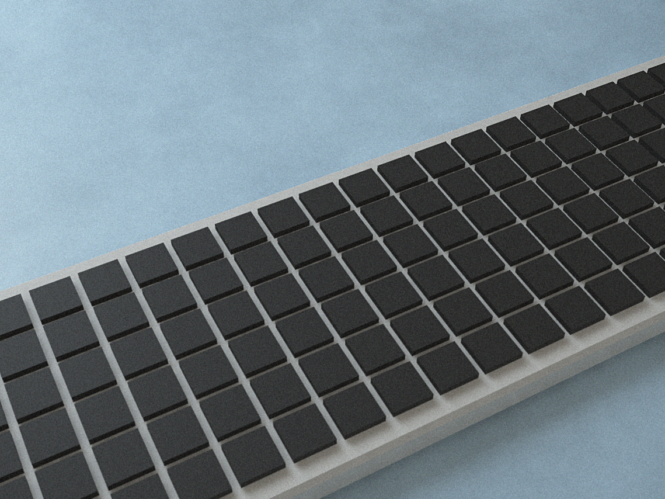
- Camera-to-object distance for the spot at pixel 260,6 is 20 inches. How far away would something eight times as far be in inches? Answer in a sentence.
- Going by the figure you gave, it's 160 inches.
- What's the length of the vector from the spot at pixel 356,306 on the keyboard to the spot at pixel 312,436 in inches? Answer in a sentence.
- I get 2.3 inches.
